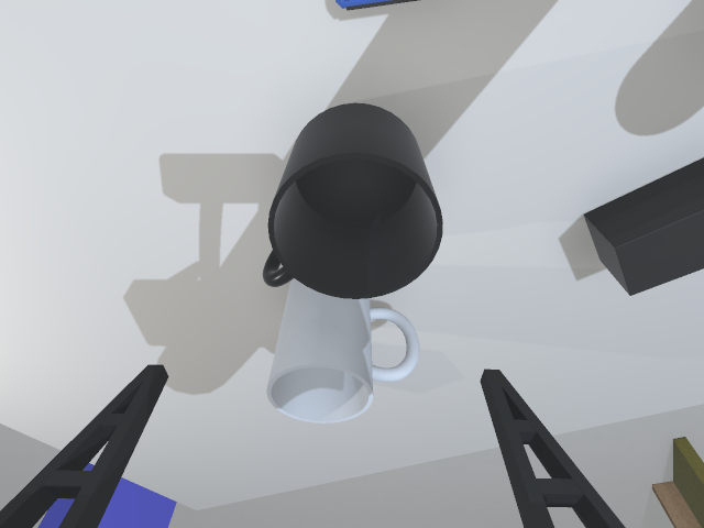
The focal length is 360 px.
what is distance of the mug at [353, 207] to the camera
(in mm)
263 millimetres
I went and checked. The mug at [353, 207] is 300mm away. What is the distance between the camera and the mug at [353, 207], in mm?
300 millimetres
